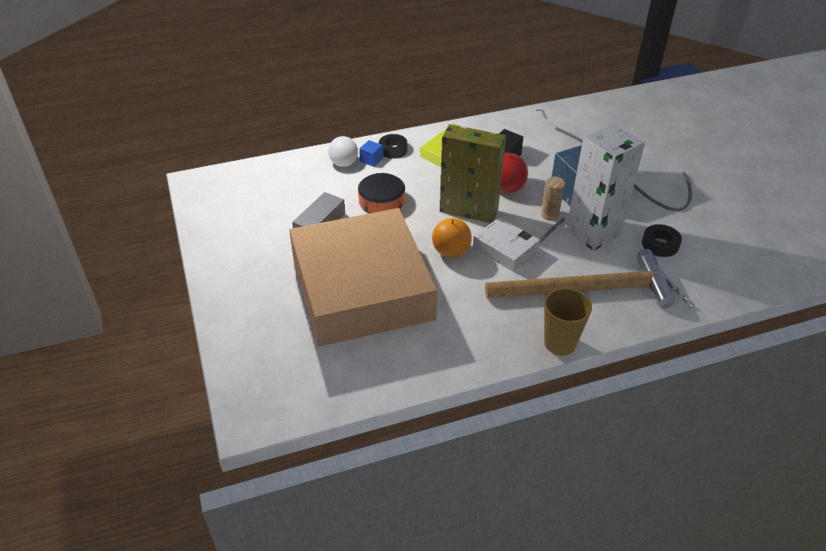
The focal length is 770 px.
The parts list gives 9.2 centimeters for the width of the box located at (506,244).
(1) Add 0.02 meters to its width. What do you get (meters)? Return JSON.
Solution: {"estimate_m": 0.112}
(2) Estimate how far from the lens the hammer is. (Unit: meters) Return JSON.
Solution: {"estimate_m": 1.225}
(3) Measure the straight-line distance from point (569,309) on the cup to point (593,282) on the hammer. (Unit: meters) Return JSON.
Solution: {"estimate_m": 0.102}
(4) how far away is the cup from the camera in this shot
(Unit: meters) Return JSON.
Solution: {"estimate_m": 1.148}
